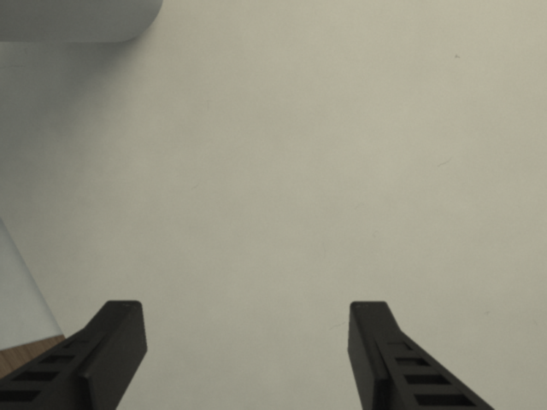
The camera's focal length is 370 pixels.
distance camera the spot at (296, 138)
18.3 cm
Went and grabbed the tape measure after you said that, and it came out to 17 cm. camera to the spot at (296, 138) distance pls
17 cm
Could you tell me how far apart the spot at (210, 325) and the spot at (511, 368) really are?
16.8 cm
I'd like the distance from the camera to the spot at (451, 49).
15.7 cm
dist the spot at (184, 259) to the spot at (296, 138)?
8.4 cm
